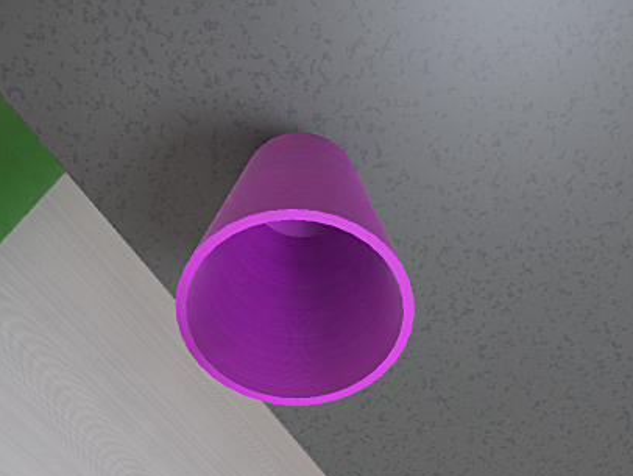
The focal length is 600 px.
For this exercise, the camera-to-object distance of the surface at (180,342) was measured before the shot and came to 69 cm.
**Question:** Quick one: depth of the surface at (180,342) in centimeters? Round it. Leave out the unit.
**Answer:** 69

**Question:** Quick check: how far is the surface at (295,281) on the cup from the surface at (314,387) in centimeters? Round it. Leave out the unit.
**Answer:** 6

